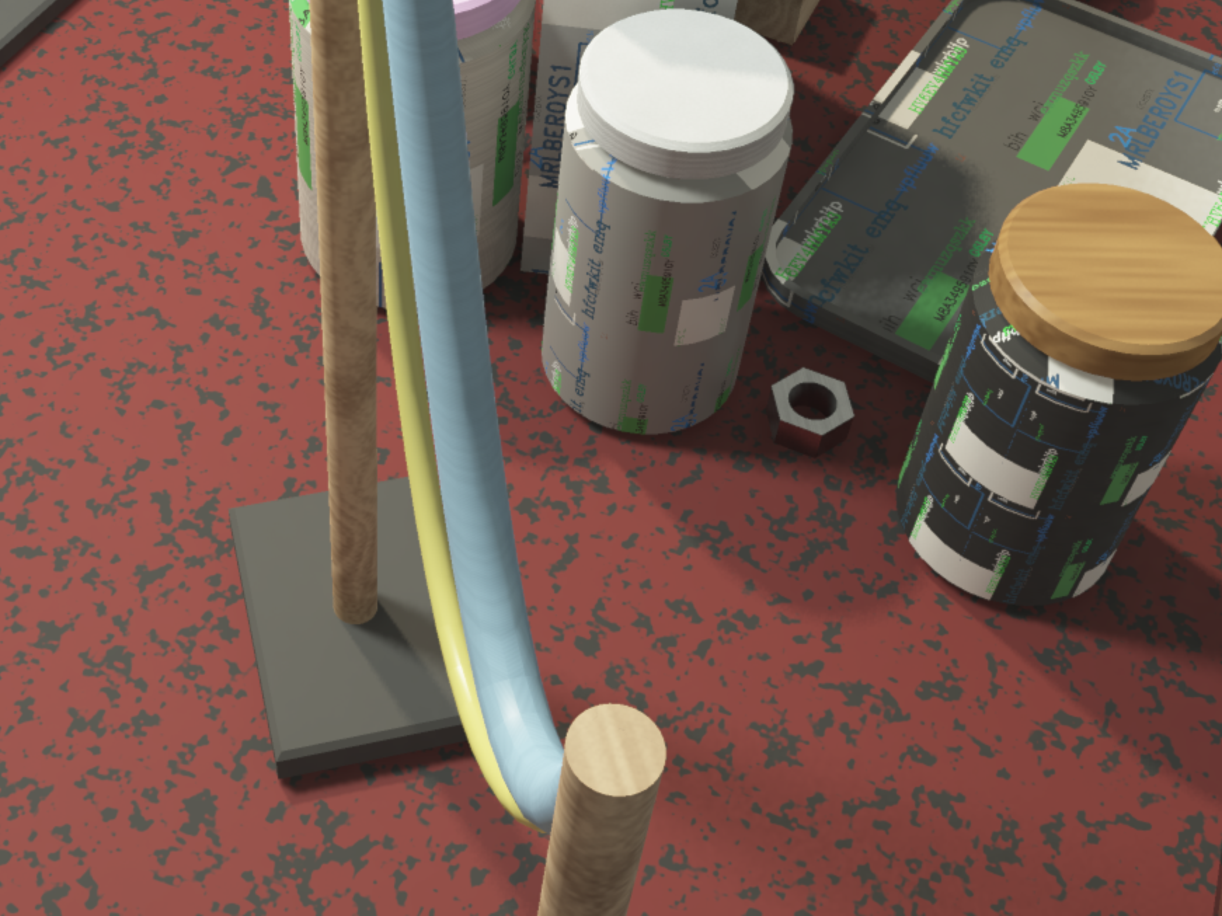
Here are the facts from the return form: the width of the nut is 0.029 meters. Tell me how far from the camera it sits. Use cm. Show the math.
Real span ≈ 2.9 cm (your figure)
Endpoints: (769, 398), (849, 427)
Span in the image = sqrt((849 - 769)^2 + (427 - 398)^2) = 85 px
Focal length ≈ 1770 px
Distance from the camera = focal length * real span / span in the image = 1770 * 2.9 / 85 = 60.4 cm
